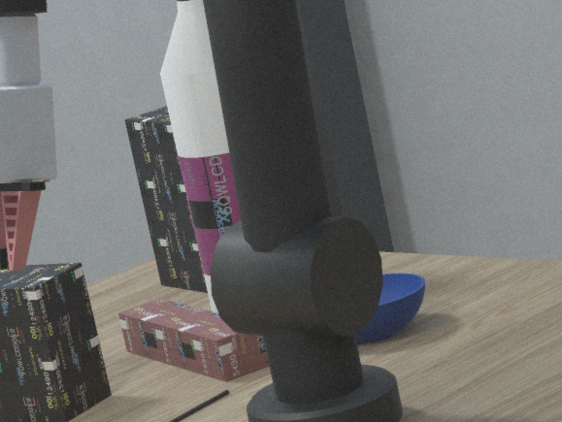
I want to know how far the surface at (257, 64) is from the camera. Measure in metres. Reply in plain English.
Maybe 1.91 meters.
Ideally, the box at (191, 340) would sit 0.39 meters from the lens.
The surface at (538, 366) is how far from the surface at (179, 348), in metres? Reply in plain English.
0.35 meters
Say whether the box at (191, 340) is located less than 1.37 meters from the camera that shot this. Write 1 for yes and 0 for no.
0
